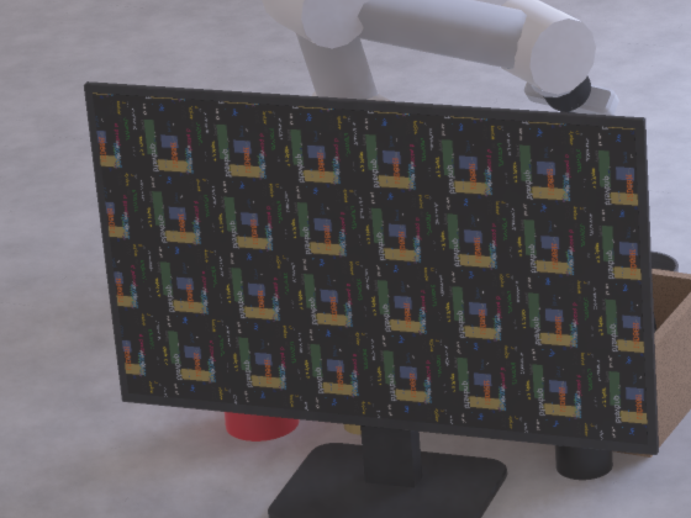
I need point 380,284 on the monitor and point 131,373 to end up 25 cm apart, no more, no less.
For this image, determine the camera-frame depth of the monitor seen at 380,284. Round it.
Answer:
I'd estimate 313 cm.
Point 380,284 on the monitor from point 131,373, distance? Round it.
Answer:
Approximately 32 cm.
